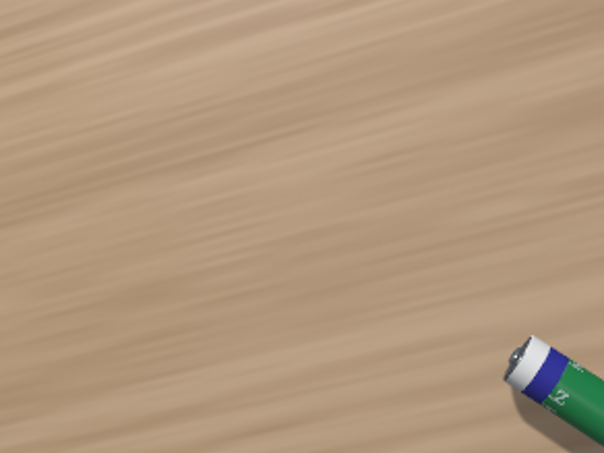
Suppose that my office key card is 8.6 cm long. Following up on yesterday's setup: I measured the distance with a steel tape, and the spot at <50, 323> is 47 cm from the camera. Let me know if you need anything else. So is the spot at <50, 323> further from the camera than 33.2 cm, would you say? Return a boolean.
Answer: true
